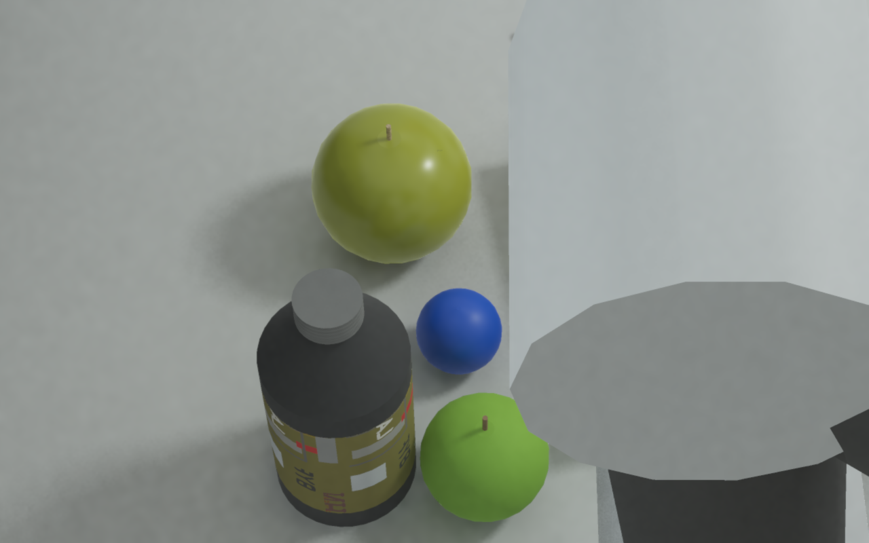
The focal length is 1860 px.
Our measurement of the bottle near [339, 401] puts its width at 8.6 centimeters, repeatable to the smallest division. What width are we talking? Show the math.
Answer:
True span = 8.6 cm (given)
There's nothing to calculate: the width is 8.6 cm.
